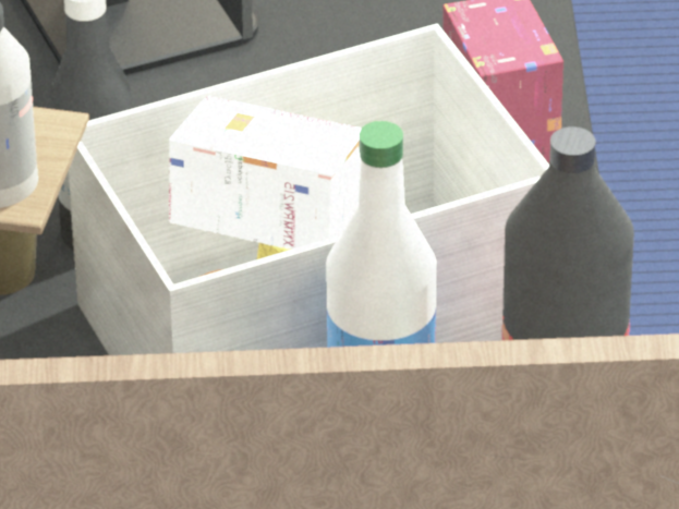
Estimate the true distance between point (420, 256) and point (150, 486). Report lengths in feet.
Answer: 1.8 ft
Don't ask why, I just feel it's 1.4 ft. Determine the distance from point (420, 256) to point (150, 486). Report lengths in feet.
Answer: 1.8 ft
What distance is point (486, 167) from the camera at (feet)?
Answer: 9.3 ft
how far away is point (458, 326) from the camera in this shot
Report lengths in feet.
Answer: 9.1 ft
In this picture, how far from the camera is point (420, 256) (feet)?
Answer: 8.5 ft
